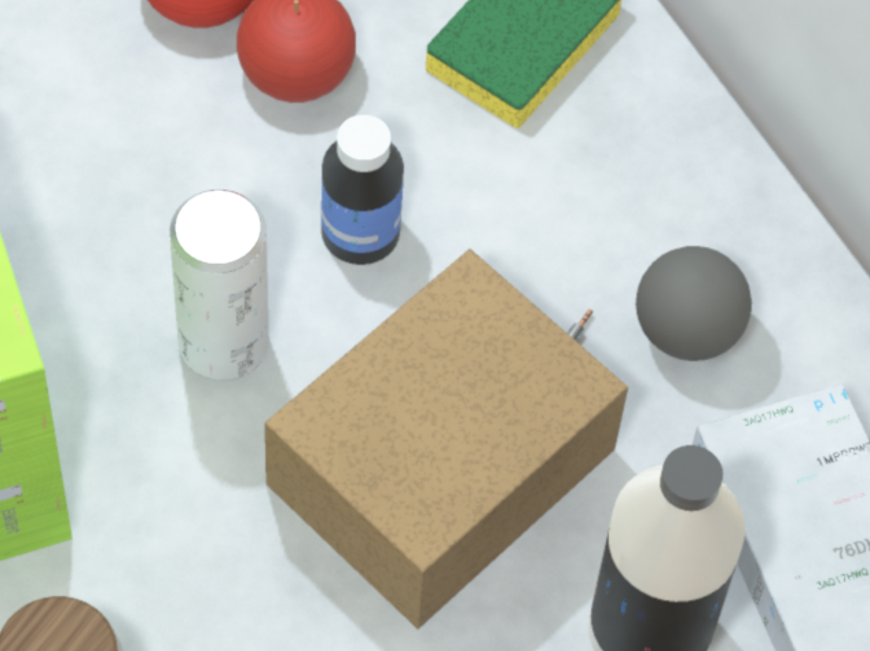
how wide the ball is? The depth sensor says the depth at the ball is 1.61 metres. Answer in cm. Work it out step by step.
Depth ~ 161.0 cm (as stated)
Endpoints: (635, 303), (751, 303)
Size in the image = 751 - 635 = 116 px
Focal length ~ 2820 px
True size = depth * size in the image / focal length = 161.0 * 116 / 2820 = 6.6 cm
